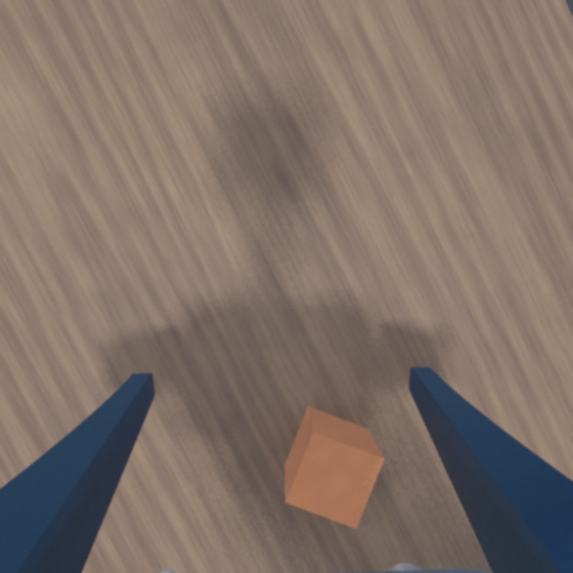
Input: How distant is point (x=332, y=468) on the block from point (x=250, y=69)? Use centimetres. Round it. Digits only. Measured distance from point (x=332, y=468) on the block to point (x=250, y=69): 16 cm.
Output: 16
